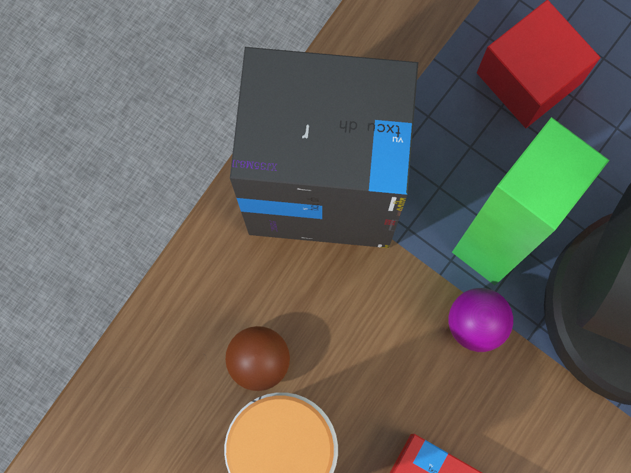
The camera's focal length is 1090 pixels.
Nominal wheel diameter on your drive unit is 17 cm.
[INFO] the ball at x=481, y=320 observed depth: 66 cm
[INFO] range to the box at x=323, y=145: 56 cm
